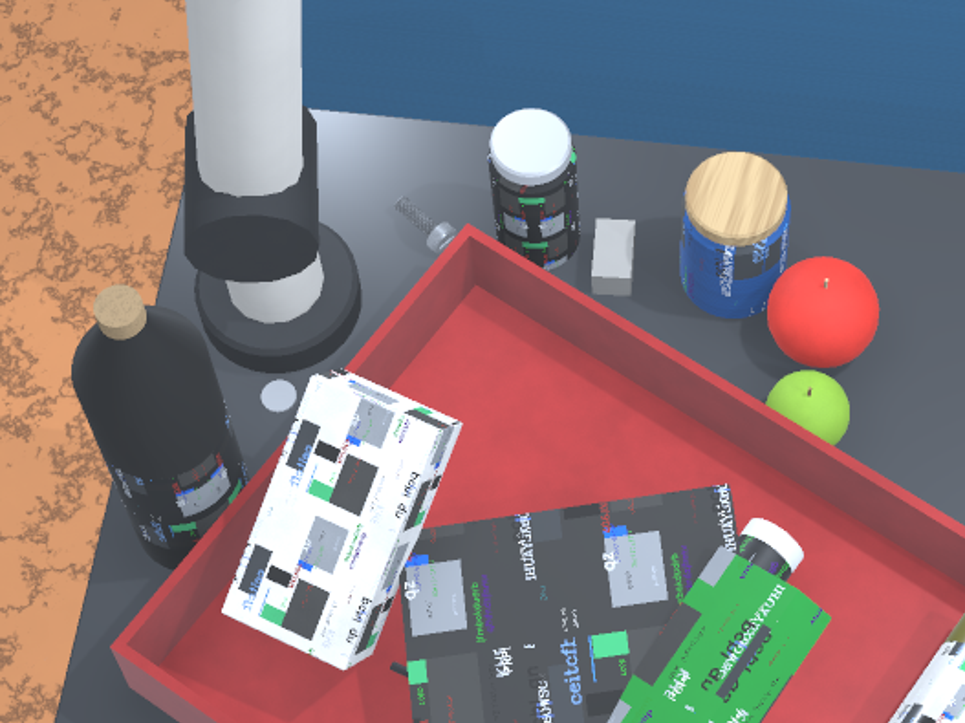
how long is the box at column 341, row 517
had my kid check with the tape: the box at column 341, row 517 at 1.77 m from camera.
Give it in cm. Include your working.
Depth ≈ 177.0 cm (given)
Edge pixels: (290, 645), (389, 393)
Size in pixels = √((389 − 290)² + (645 − 393)²) = 271 px
Focal length ≈ 2660 px
Physical size = depth × size in pixels ÷ focal length = 177.0 × 271 ÷ 2660 = 18.0 cm
